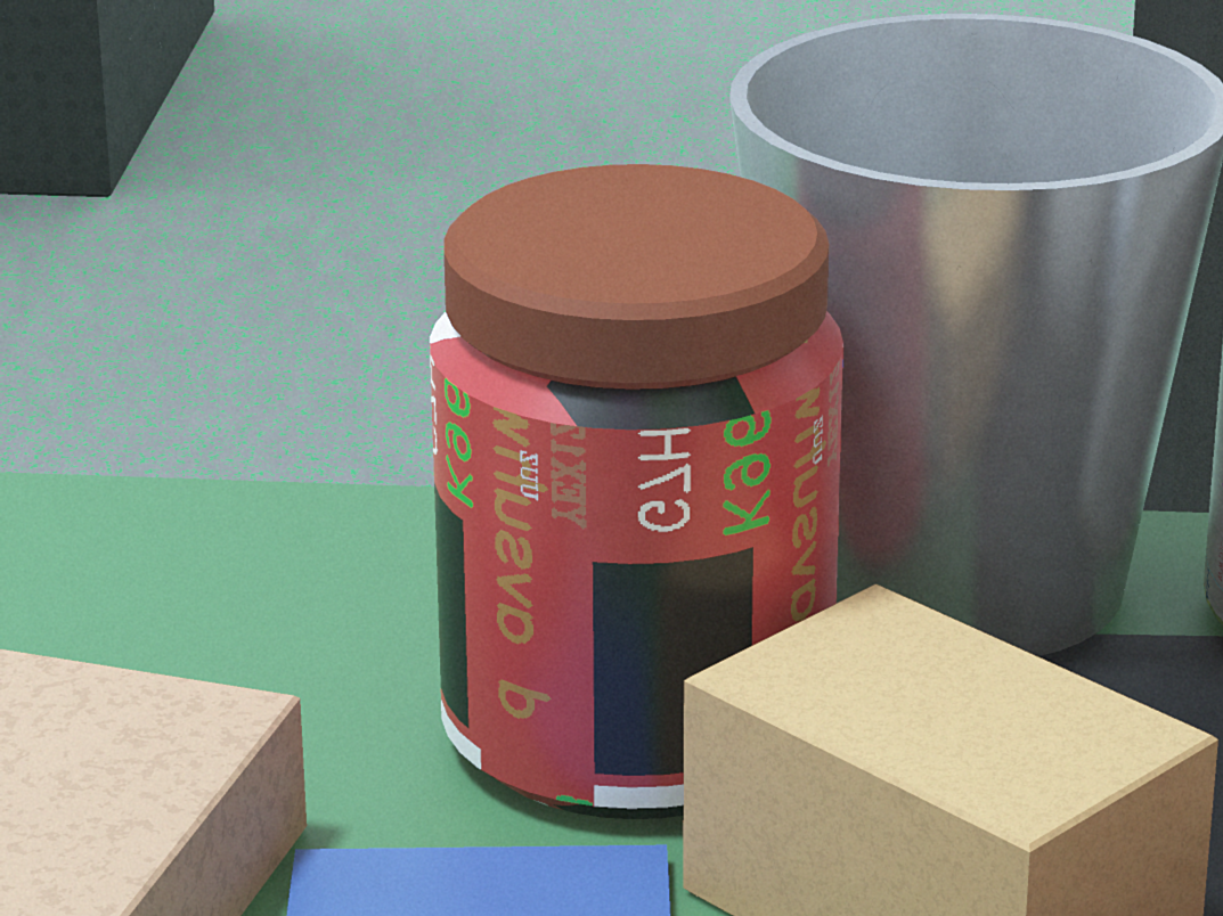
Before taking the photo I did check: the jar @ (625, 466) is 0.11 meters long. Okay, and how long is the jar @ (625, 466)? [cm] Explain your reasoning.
Real size: about 11.0 cm (as stated)
There's nothing to calculate: the length is 11.0 cm.
